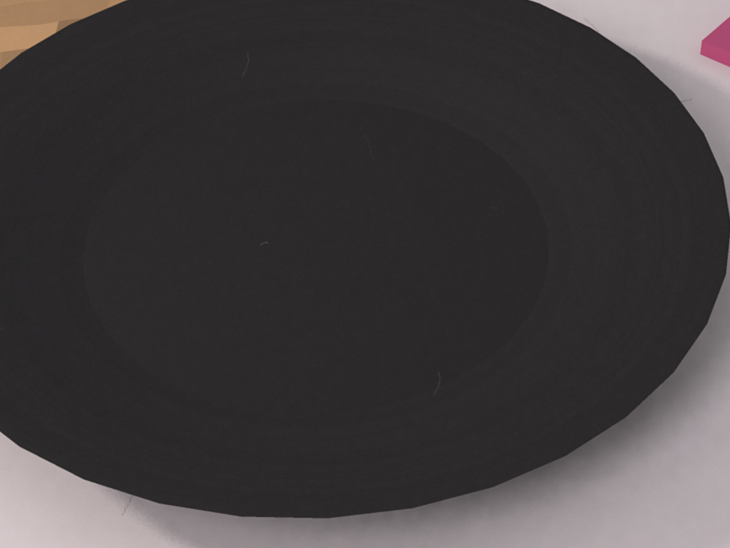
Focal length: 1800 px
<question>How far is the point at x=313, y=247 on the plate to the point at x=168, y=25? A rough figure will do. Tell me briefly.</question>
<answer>Straight line: 5 inches.</answer>
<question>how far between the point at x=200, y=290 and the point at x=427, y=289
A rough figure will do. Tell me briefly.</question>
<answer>approx 3 inches</answer>
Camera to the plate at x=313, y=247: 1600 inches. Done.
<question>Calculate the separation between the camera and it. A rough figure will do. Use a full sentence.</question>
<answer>Roughly 24 inches. The 1600 inches figure must have the wrong number or unit.</answer>
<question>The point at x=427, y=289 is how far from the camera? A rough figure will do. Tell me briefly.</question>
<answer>Maybe 23 inches.</answer>
